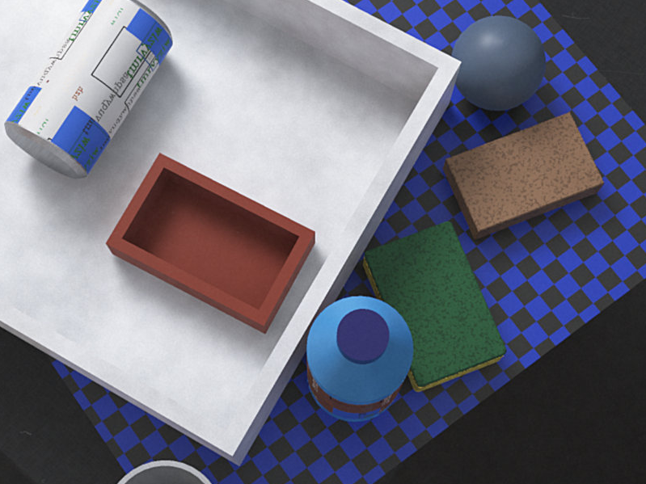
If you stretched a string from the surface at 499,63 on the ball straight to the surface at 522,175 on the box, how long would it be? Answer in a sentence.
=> They're about 8.1 cm apart.
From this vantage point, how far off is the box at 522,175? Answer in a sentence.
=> The box at 522,175 sits about 83.7 cm away.
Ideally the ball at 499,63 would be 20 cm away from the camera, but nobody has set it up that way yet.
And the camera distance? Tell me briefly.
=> Maybe 81.5 cm.
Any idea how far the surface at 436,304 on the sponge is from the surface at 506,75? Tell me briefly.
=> Estimated: 16.3 cm.
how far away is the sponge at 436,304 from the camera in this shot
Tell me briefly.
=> Maybe 80.5 cm.
